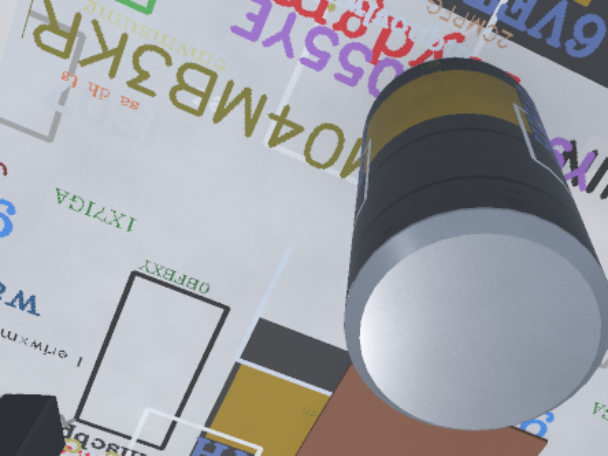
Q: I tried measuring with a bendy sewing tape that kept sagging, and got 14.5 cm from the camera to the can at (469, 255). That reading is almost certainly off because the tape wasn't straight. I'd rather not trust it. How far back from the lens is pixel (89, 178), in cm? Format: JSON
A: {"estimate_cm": 32.5}
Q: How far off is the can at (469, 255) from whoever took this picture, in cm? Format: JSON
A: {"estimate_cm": 18.4}
